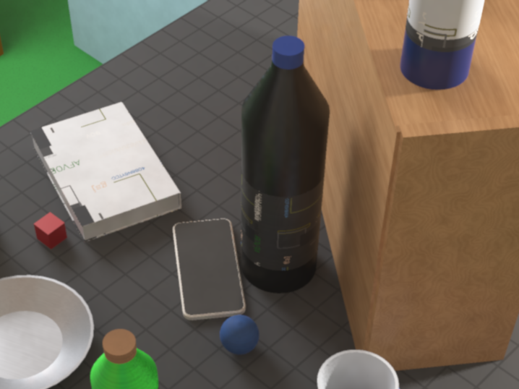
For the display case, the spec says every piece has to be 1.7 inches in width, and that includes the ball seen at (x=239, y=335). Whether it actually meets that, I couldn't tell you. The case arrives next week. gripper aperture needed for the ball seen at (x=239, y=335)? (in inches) approximately 1.6 inches
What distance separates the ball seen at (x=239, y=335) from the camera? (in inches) approximately 44.2 inches
